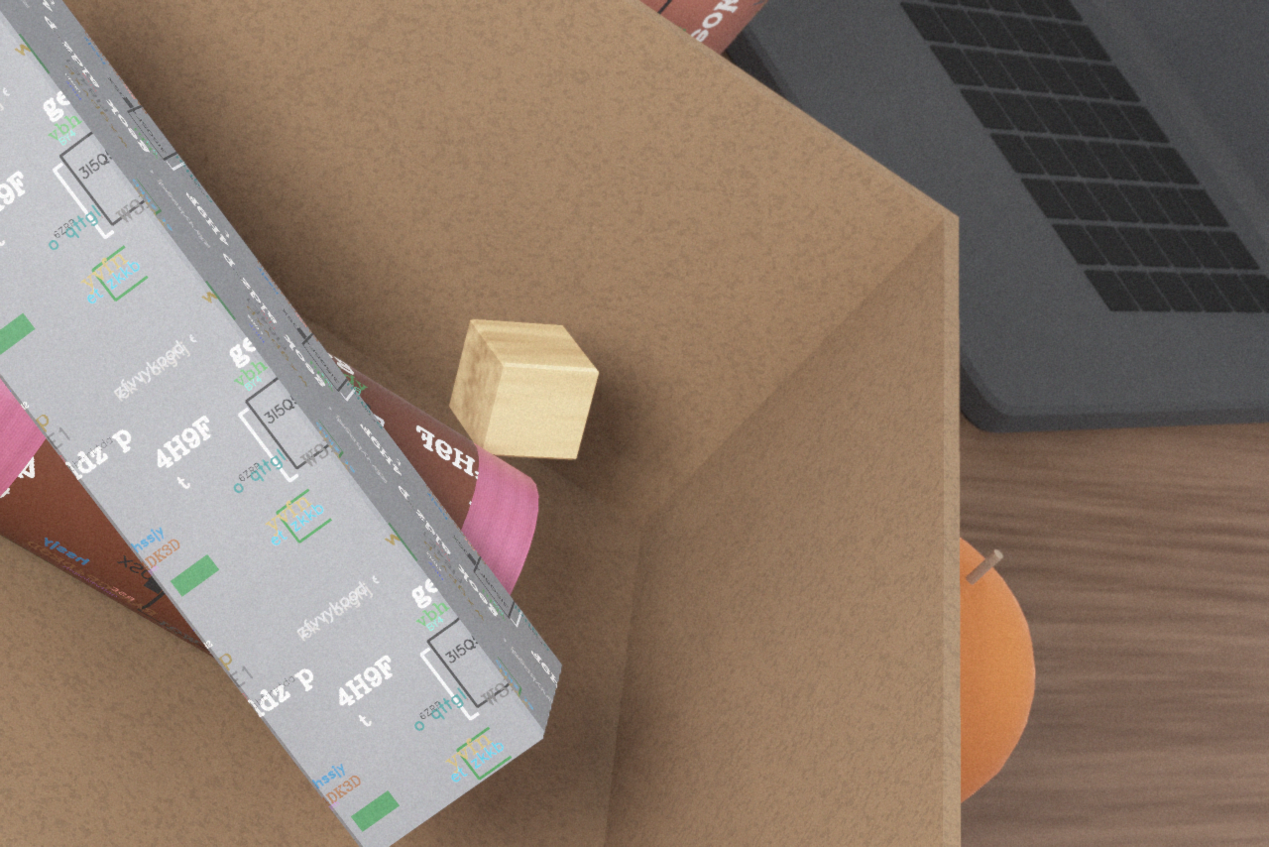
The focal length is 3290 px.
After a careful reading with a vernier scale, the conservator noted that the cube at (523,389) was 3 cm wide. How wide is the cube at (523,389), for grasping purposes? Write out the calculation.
Actual size ~ 3.0 cm (as stated)
So the width is 3.0 cm.
